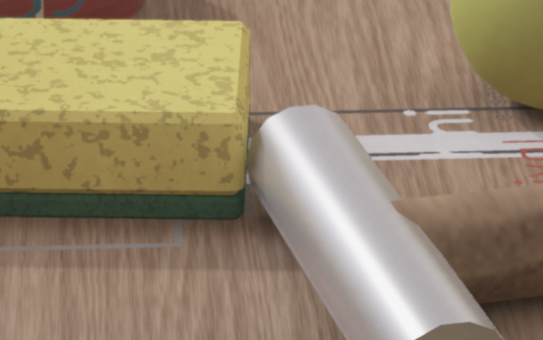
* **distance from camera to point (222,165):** 61 cm
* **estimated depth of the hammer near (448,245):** 56 cm
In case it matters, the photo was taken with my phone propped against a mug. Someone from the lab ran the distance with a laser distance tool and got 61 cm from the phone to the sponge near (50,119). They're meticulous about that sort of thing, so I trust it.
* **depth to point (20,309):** 58 cm
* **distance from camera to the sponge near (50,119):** 61 cm
